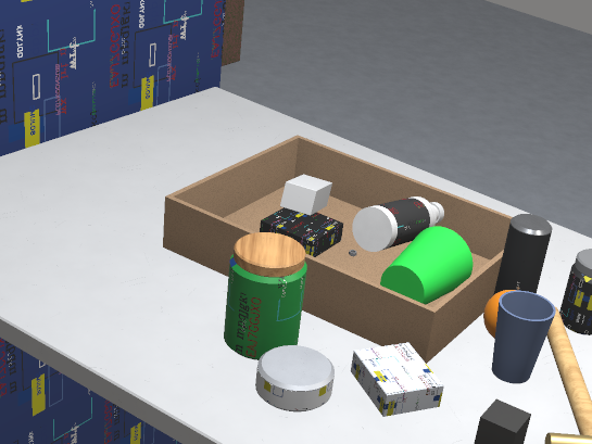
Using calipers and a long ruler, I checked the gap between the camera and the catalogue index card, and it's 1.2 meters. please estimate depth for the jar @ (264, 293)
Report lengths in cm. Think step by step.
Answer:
Physical size ≈ 8.5 cm
Endpoints: (227, 293), (302, 299)
Size in the image = √((302 − 227)² + (299 − 293)²) = 75 px
Focal length ≈ 1100 px
Distance from the camera = focal length × physical size ÷ size in the image = 1100 × 8.5 ÷ 75 = 124.7 cm
